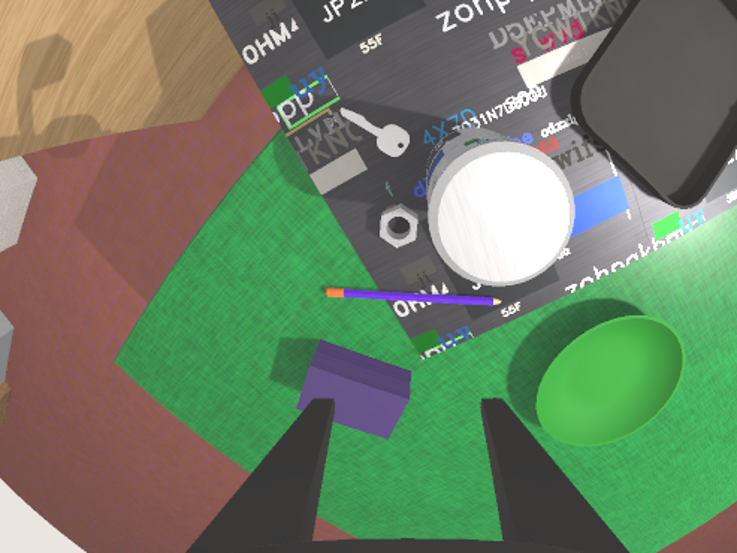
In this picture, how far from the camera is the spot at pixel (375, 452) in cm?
39.9
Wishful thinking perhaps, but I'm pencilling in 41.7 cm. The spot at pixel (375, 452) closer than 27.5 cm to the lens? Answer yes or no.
No.
